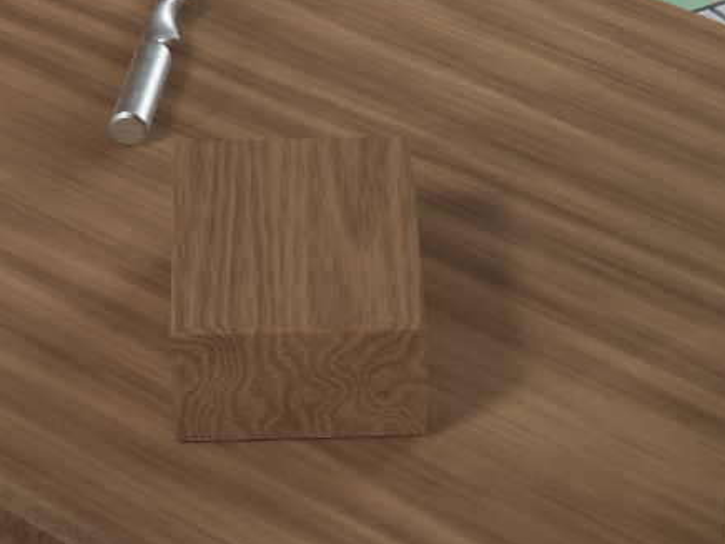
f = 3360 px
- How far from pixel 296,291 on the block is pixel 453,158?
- approximately 4.4 inches
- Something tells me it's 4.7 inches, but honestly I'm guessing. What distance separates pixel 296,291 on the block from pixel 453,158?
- approximately 4.4 inches
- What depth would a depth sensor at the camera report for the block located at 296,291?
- approximately 26.8 inches
